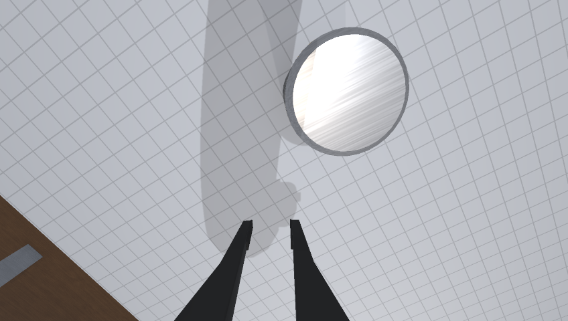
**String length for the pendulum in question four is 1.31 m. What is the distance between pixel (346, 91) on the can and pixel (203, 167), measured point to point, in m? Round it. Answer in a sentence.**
Going straight from pixel (346, 91) on the can to pixel (203, 167) covers 0.19 m.

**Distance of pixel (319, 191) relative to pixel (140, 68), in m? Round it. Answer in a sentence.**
A straight line from pixel (140, 68) to pixel (319, 191) would be 0.23 m long.

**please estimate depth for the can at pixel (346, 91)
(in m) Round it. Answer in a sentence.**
Along the camera's viewing axis, the can at pixel (346, 91) is 0.12 m out.

